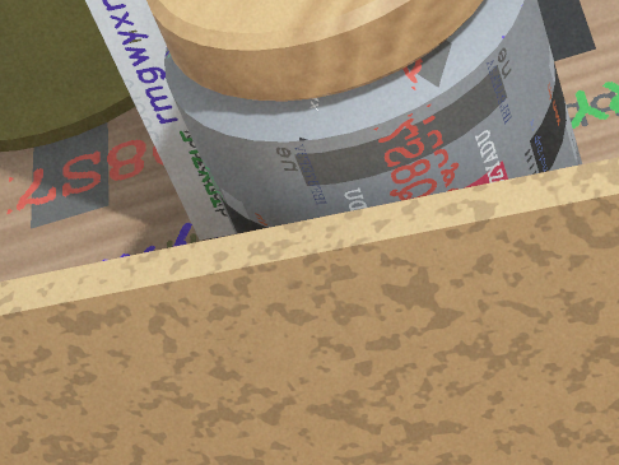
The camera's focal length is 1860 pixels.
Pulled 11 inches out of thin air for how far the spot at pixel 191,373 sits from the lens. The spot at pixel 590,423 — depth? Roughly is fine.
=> about 13 inches
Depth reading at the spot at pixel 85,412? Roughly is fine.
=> about 13 inches
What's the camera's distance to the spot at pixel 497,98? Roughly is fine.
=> about 13 inches
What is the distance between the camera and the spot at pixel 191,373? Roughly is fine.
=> about 13 inches
